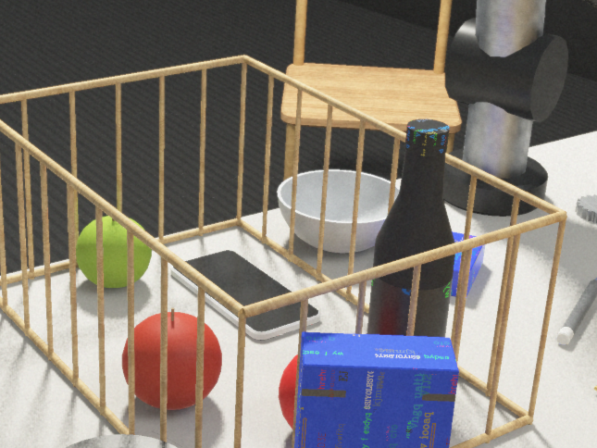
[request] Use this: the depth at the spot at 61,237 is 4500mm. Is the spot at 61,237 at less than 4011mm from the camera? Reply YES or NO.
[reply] NO
